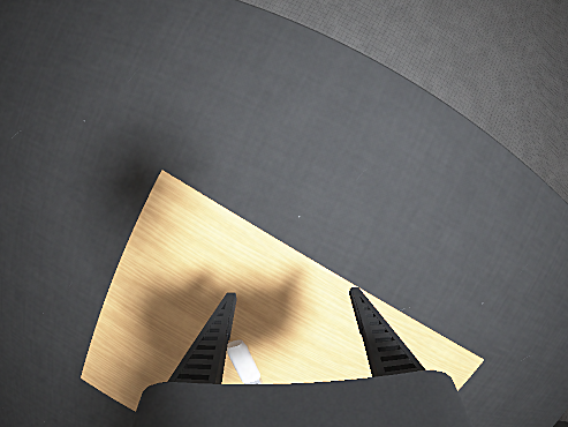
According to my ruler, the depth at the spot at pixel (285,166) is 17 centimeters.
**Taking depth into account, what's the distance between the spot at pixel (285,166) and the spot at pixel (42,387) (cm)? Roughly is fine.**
28 centimeters

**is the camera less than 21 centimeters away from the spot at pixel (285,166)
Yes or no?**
yes

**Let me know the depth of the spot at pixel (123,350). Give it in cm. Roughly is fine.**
19 centimeters

